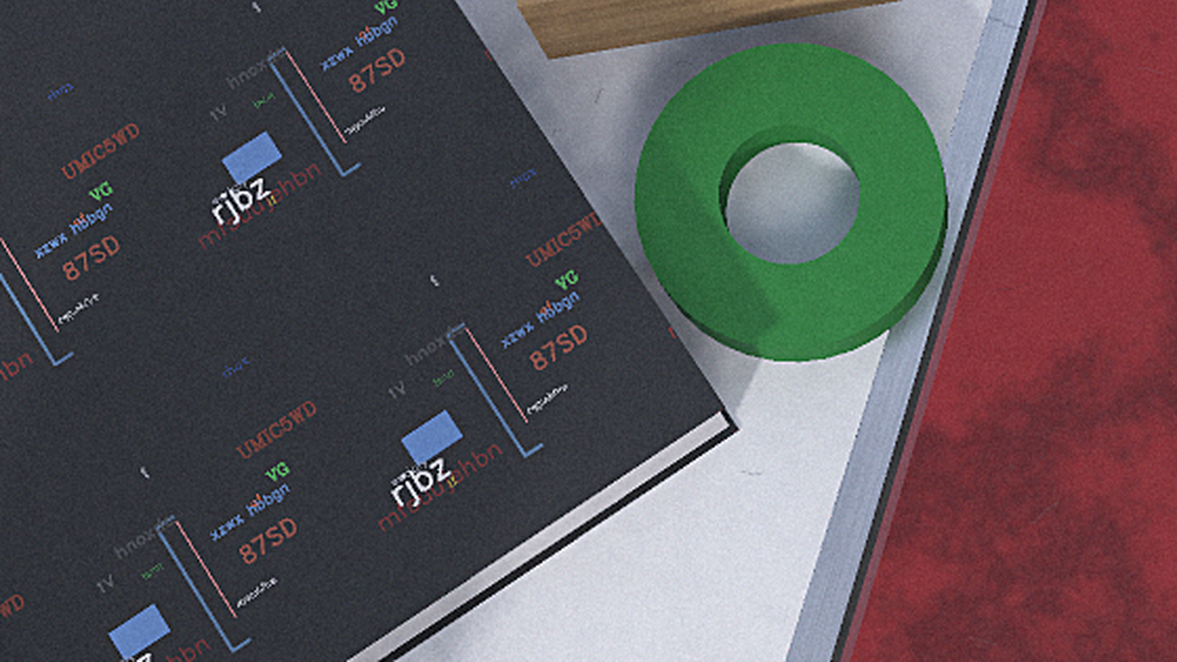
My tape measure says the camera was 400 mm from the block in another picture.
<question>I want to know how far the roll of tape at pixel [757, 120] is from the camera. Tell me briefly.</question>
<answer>About 931 mm.</answer>
